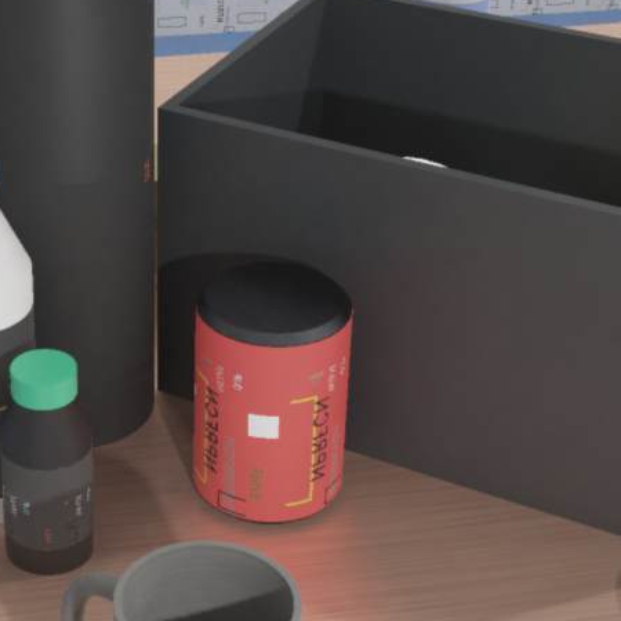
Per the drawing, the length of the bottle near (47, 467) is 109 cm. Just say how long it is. I think there's been a mix-up: it looks like 109 mm, not 109 cm.
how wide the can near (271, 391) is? 71 mm
